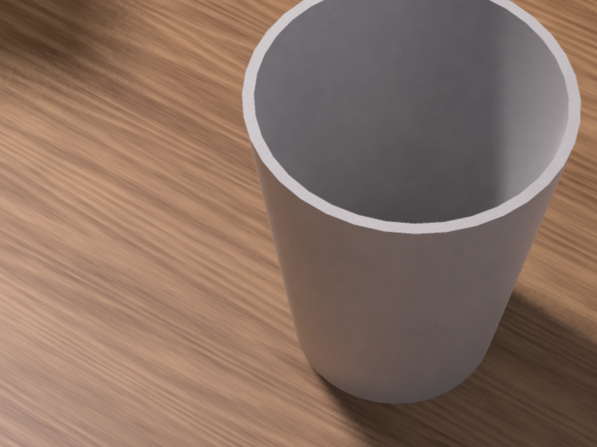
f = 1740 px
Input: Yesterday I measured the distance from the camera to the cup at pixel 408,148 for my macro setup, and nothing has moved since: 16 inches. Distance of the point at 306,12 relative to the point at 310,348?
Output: 3.2 inches.
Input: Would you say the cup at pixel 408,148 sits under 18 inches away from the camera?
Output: Yes.
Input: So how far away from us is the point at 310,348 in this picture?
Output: 15.8 inches.
